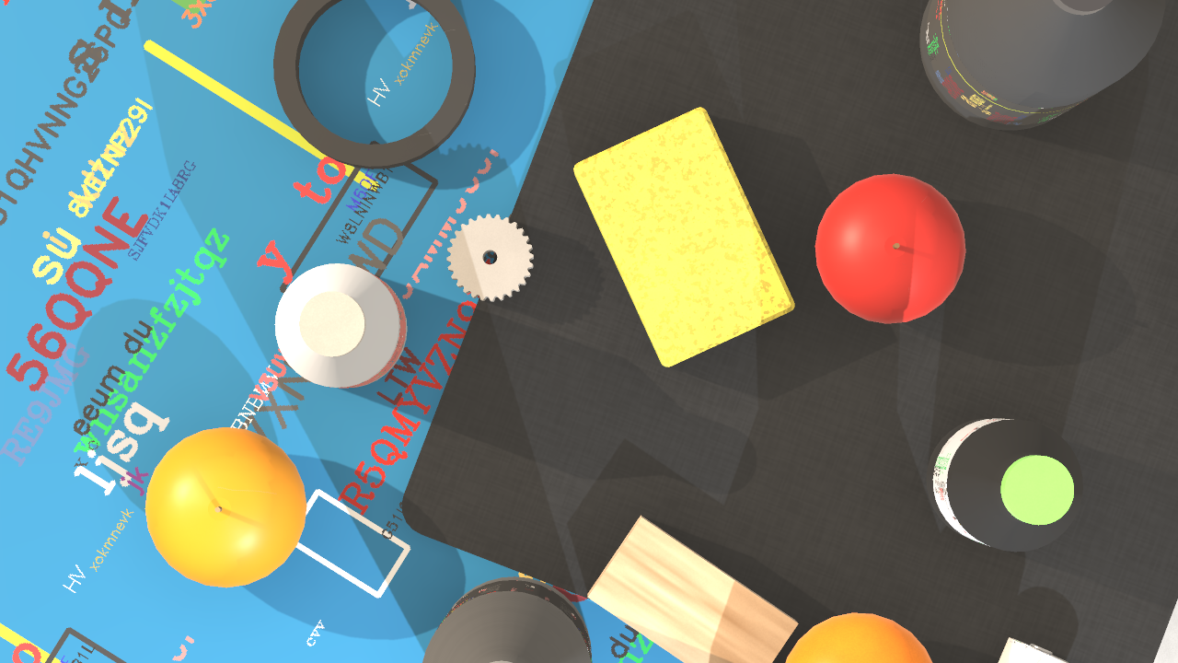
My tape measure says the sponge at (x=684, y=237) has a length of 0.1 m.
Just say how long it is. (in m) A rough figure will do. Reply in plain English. It's 0.1 m.
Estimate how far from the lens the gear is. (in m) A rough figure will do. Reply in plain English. 1.9 m from the camera.
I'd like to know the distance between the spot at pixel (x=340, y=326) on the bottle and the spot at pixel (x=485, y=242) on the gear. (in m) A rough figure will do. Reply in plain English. Straight line: 0.1 m.
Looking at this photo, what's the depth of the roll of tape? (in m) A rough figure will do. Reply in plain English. That's 1.9 m.
